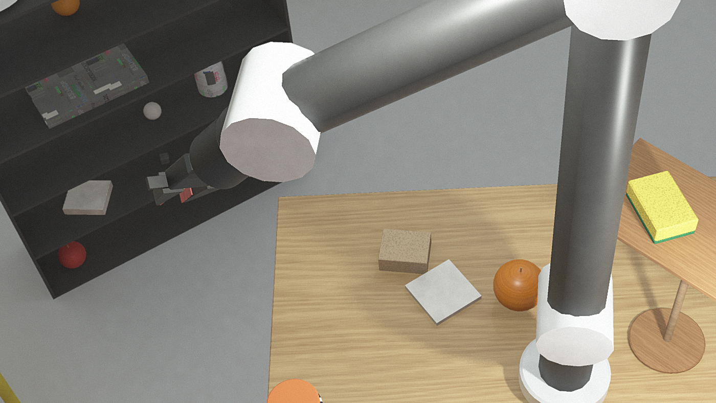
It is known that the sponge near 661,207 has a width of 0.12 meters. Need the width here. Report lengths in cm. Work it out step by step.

True size ≈ 12.0 cm (from the question)
So the width is 12.0 cm.
